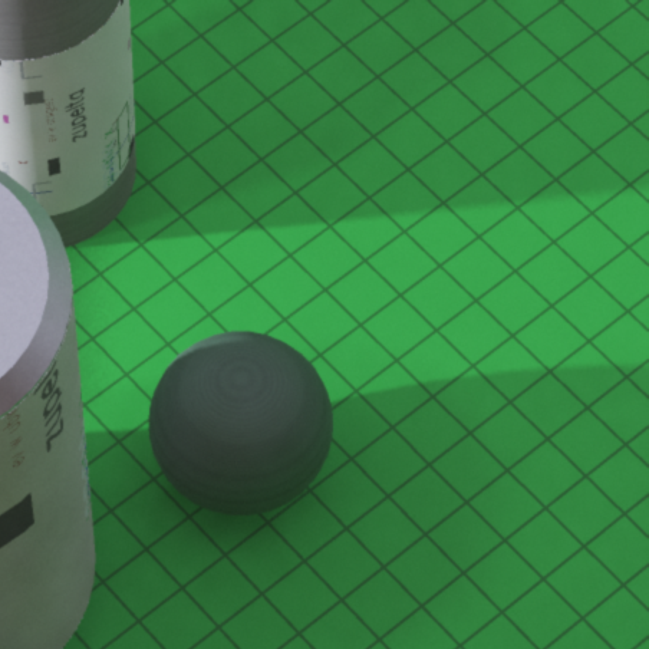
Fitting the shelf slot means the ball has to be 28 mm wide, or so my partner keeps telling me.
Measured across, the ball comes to 39 mm.
